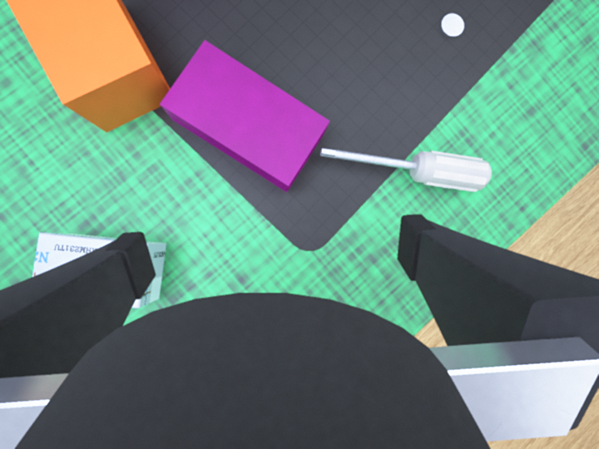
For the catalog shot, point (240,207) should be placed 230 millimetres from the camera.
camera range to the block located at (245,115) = 201 millimetres
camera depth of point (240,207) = 225 millimetres
